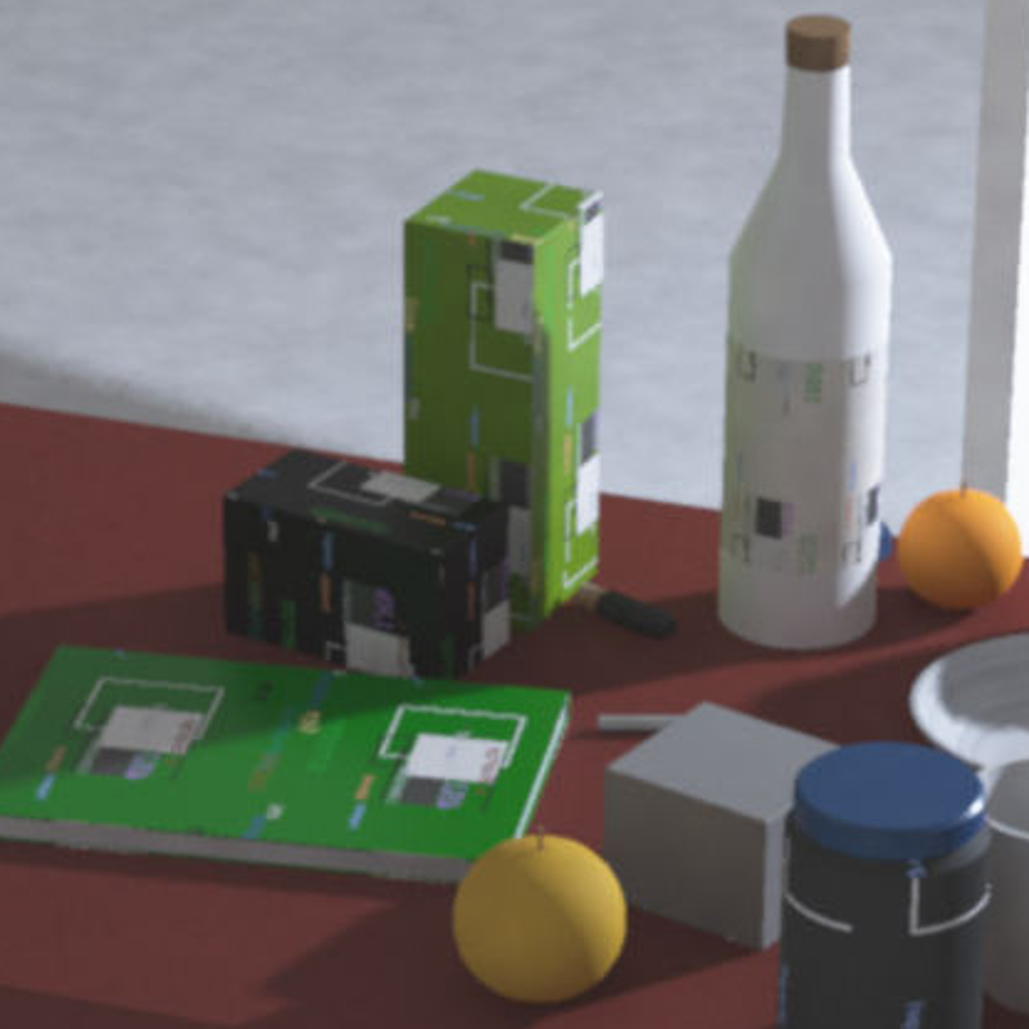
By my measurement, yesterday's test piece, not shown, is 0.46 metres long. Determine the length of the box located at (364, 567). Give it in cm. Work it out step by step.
Distance ≈ 251.6 cm
Endpoints: (224, 532), (506, 606)
Size in the image = √((506 - 224)² + (606 - 532)²) = 292 px
Focal length ≈ 5310 px
Physical size = distance × size in the image / focal length = 251.6 × 292 / 5310 = 13.8 cm
